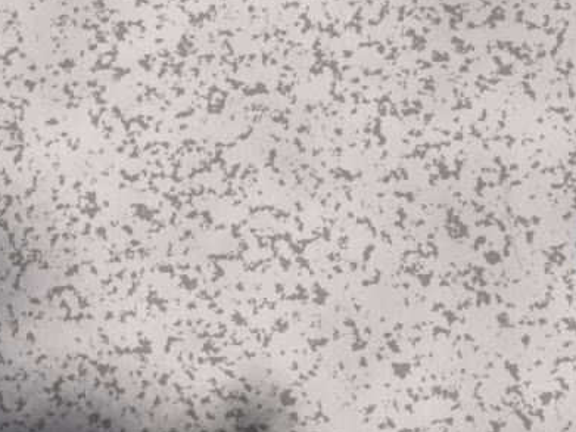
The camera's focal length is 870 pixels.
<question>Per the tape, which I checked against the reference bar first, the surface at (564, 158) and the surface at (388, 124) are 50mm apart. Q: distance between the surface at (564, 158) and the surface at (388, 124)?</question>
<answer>50mm.</answer>
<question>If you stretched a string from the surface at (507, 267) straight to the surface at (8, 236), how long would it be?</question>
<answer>About 142mm.</answer>
